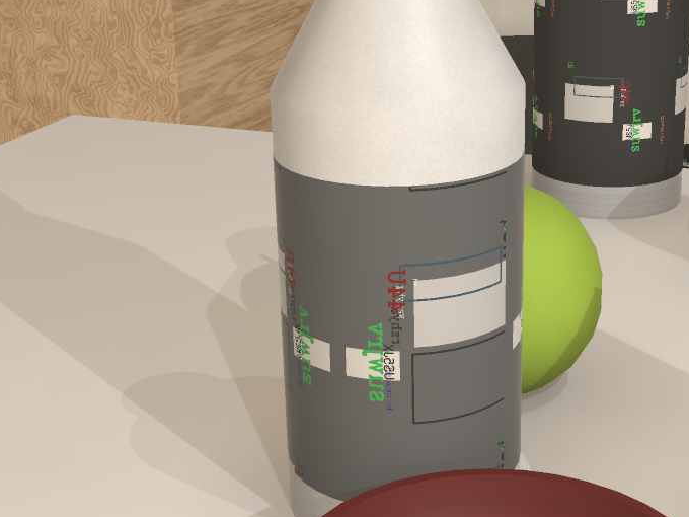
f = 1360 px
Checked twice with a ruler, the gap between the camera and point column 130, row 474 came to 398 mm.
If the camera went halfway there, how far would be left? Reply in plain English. That would be 199 mm.
